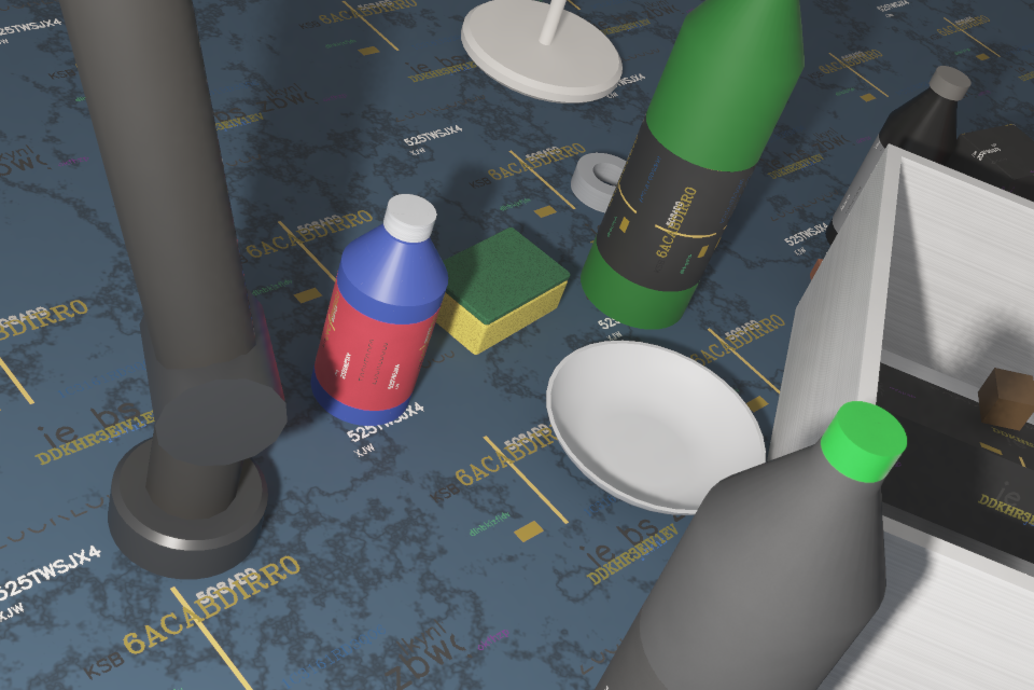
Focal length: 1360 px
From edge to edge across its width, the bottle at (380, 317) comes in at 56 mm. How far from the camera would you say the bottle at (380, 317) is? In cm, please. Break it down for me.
Real span = 5.6 cm, as given
Endpoints: (331, 293), (434, 324)
Apparent span = √((434 - 331)² + (324 - 293)²) = 108 px
Distance from the camera = focal length · real span / apparent span = 1360 · 5.6 / 108 = 70.5 cm
